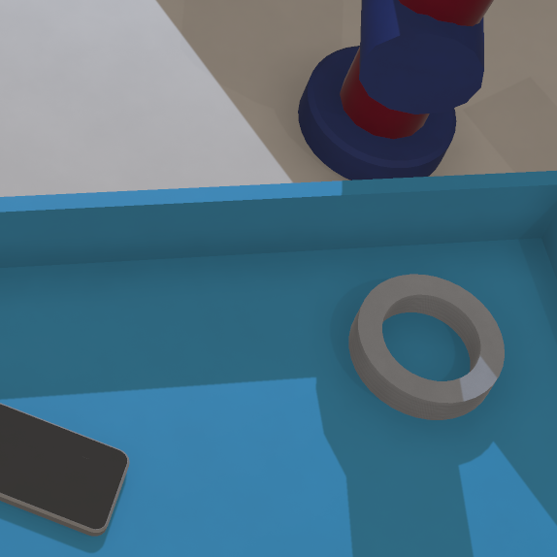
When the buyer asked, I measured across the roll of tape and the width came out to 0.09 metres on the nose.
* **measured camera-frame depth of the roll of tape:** 1.52 metres.
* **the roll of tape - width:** 0.09 metres.
